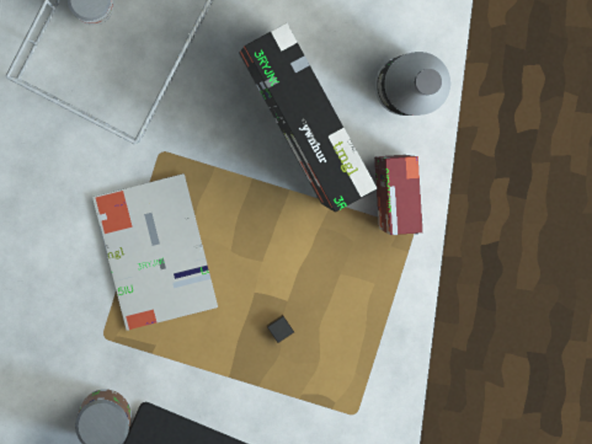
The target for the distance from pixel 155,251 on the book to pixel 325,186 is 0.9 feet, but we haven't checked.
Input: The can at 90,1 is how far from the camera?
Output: 9.4 feet
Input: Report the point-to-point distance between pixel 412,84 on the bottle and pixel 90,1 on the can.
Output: 1.4 feet
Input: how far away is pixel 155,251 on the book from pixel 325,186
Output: 1.1 feet
